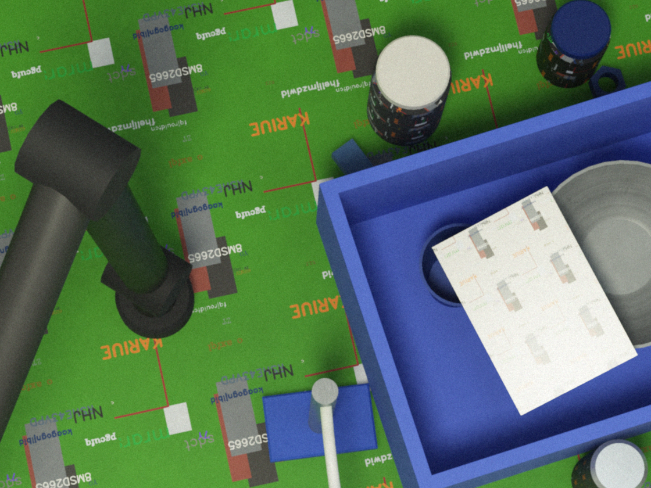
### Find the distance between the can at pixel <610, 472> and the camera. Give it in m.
1.86

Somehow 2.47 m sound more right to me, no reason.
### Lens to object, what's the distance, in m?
1.86

